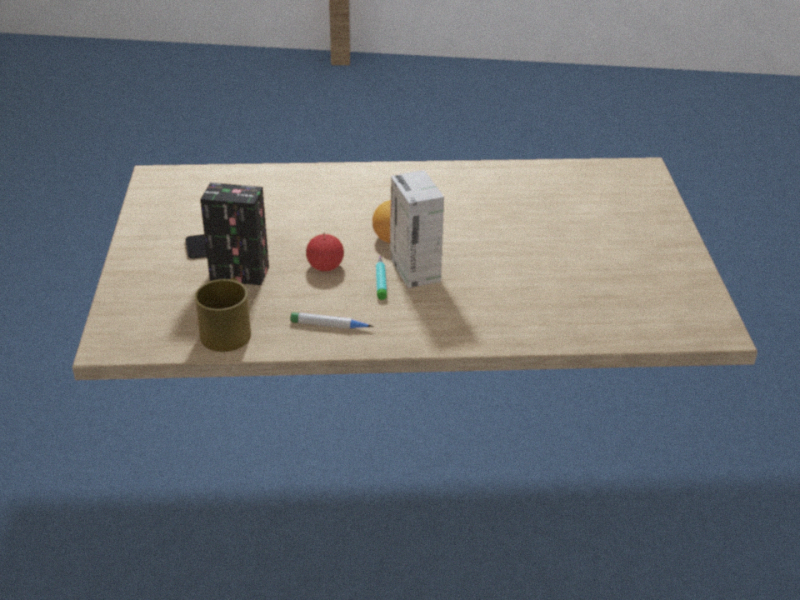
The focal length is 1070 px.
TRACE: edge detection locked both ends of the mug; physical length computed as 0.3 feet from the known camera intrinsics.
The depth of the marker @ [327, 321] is 4.5 feet.
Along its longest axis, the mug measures 0.3 feet.
